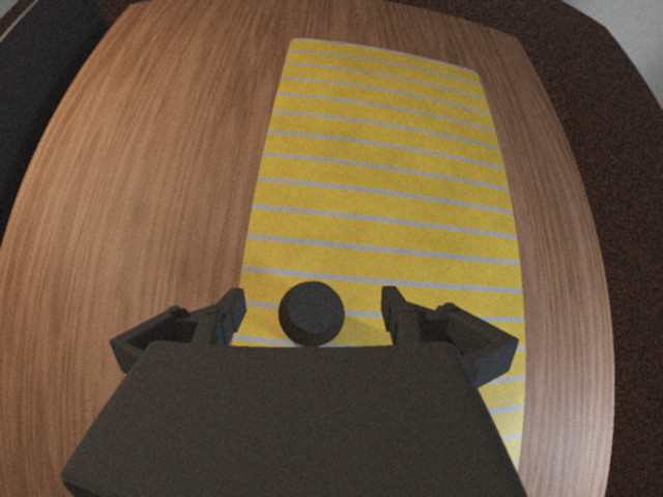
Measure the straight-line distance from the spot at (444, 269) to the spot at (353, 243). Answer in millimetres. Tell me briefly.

About 99 mm apart.

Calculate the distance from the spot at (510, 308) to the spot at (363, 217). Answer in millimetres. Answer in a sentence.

They're about 190 mm apart.

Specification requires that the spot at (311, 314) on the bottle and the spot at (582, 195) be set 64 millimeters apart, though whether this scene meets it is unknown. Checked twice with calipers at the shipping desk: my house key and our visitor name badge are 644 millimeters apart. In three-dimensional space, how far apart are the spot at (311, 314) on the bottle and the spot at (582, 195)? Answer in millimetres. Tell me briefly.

Close to 460 mm.

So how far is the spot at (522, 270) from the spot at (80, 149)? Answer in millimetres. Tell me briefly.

Roughly 576 mm in a straight line.

